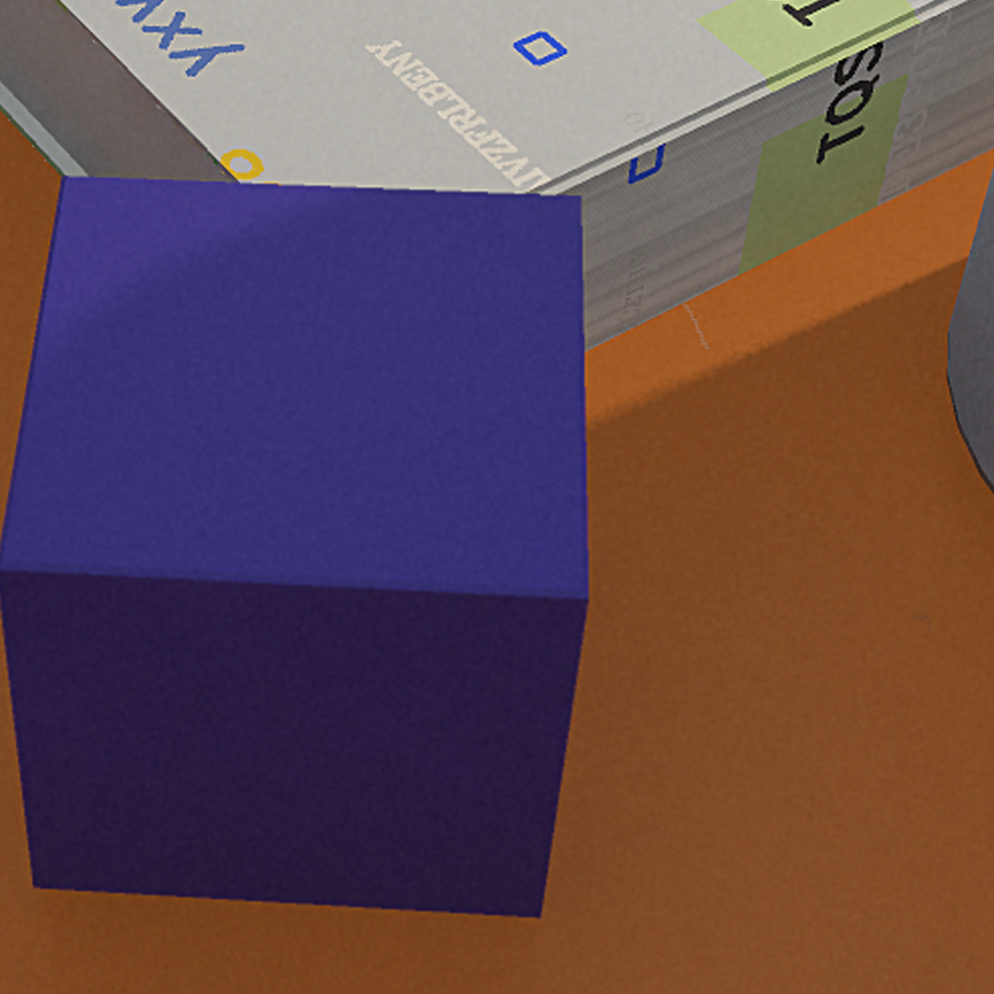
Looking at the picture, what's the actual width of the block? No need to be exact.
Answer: 4 cm.
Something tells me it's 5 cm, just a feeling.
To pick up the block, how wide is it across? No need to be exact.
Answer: 4 cm.
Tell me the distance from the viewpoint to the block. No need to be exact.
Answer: 20 cm.
